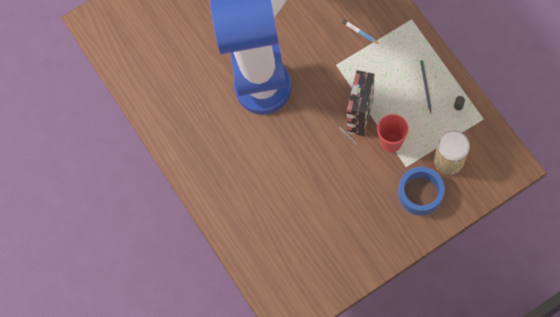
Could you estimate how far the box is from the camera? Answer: Looks like 7.2 feet.
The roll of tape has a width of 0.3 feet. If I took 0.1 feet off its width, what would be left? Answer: Going by the figure you gave, it's 0.2 feet.
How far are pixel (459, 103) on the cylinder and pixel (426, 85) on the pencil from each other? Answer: It comes to 0.3 feet.
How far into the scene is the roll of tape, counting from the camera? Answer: The camera is 7 feet from the roll of tape.
